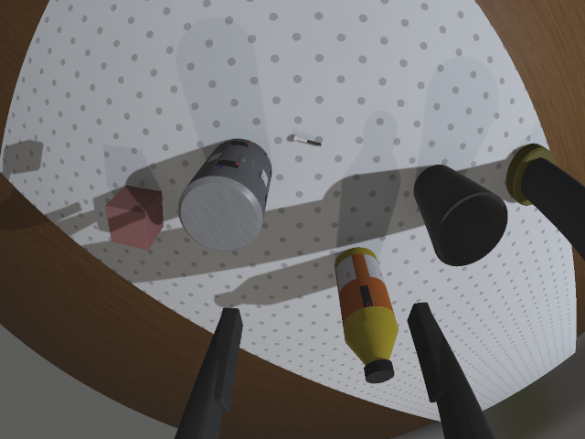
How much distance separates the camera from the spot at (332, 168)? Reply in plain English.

The spot at (332, 168) has a depth from the camera of 32.6 centimeters.

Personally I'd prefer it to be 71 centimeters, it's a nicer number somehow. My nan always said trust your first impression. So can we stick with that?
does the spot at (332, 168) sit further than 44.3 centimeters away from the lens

No.

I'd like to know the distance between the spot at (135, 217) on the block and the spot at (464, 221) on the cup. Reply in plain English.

As the crow flies, the spot at (135, 217) on the block to the spot at (464, 221) on the cup is 38.8 centimeters.

